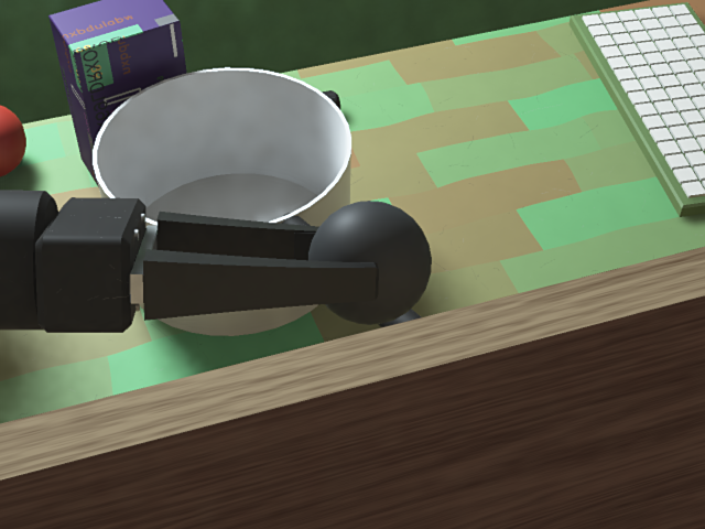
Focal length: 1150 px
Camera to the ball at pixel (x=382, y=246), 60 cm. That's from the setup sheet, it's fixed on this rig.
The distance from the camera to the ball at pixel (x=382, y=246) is 60 cm.
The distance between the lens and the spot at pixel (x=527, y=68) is 138 cm.
